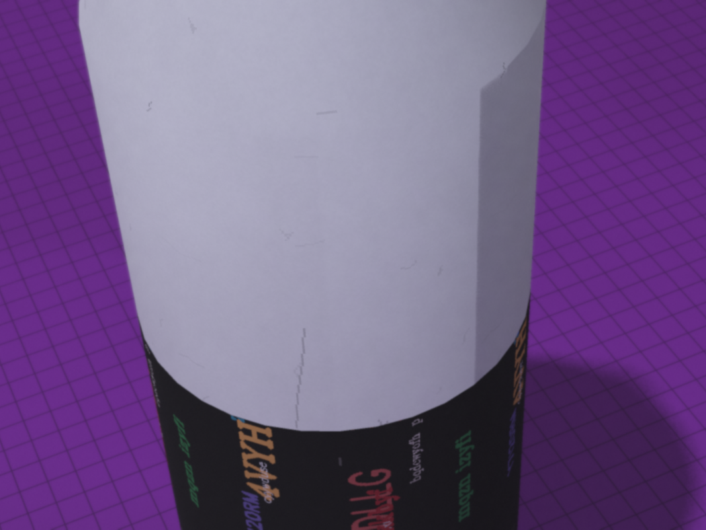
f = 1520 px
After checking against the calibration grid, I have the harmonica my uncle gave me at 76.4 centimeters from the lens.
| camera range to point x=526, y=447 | 50.1 centimeters. |
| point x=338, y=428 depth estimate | 30.8 centimeters. |
